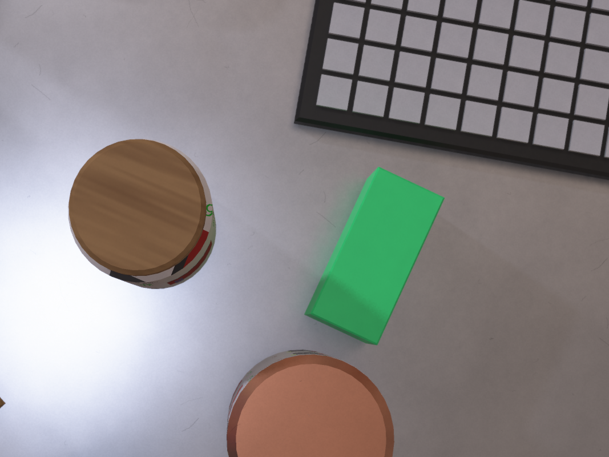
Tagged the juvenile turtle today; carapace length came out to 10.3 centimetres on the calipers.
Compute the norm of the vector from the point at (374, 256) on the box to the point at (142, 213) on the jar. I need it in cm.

13.8

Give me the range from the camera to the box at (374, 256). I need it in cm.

66.2

